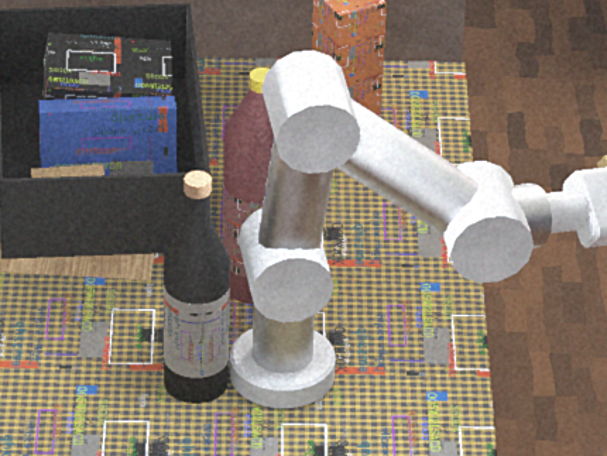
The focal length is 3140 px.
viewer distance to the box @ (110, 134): 4 meters
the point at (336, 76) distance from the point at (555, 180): 1.79 meters
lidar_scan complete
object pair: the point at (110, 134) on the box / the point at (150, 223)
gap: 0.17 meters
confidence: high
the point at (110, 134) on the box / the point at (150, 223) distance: 0.17 meters
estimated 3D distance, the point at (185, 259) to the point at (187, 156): 0.52 meters
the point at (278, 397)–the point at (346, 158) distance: 0.34 meters
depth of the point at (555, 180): 5.3 meters
